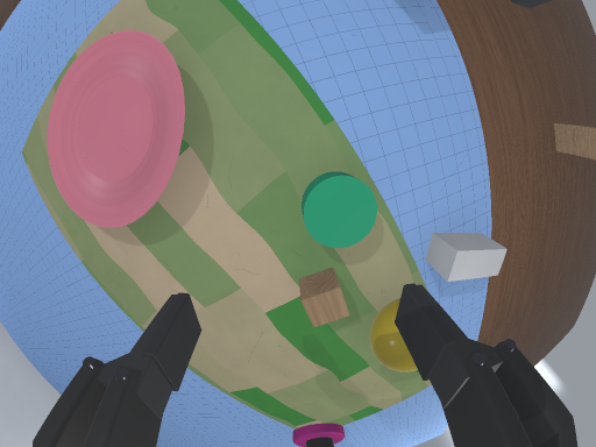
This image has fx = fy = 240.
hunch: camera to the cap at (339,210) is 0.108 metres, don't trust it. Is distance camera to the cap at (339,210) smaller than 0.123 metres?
No.
